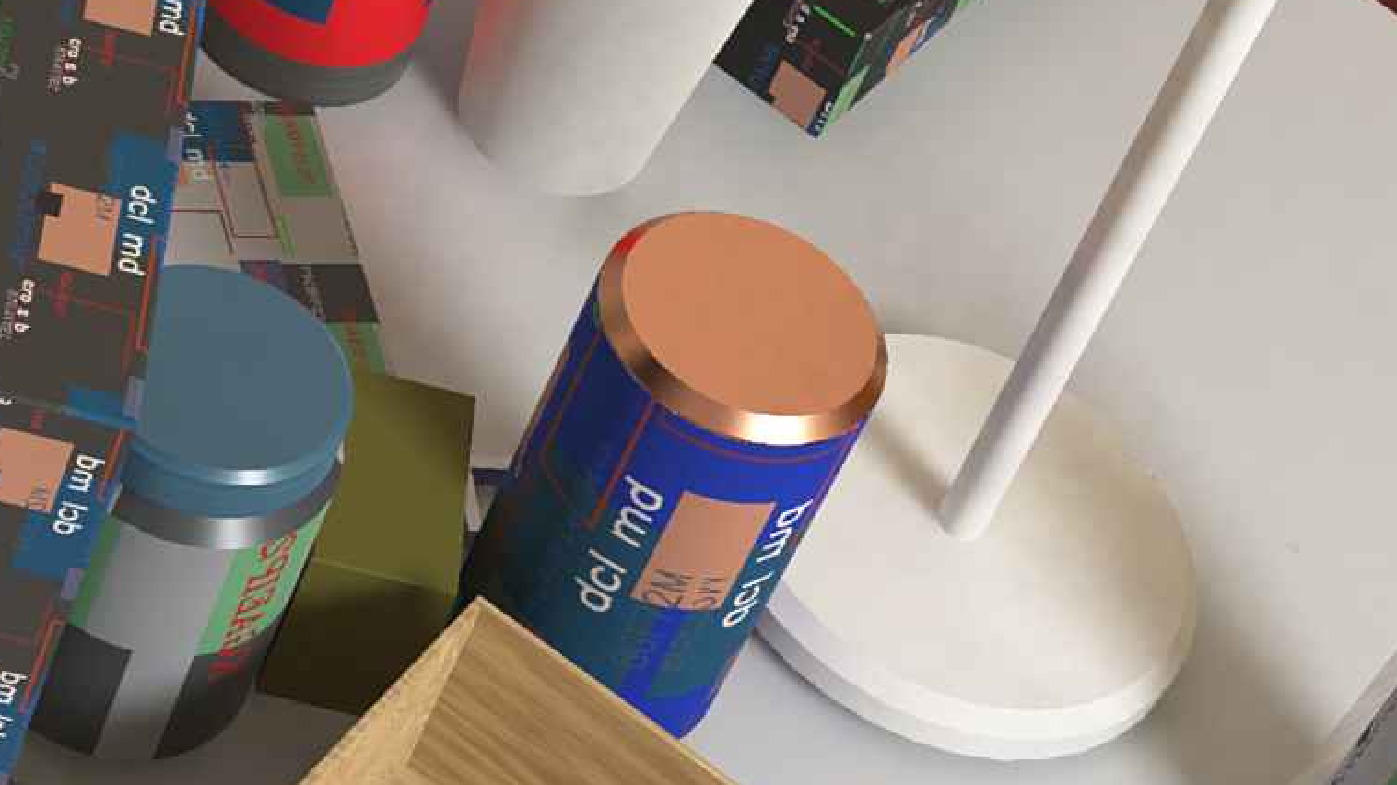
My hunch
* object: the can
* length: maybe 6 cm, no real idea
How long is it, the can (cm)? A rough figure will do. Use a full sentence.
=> Along its longest axis, the can measures 11 cm.
